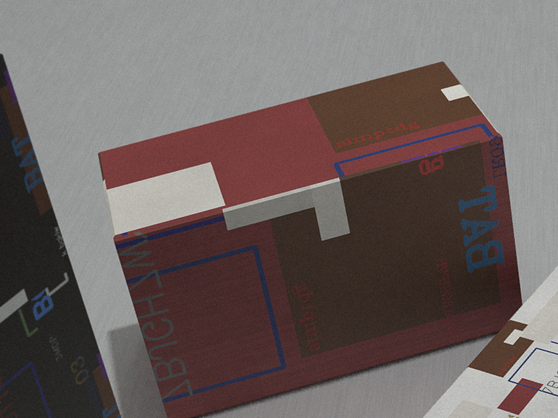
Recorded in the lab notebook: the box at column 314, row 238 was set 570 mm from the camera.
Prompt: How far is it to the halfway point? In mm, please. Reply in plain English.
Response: Going by the figure you gave, it's 285 mm.

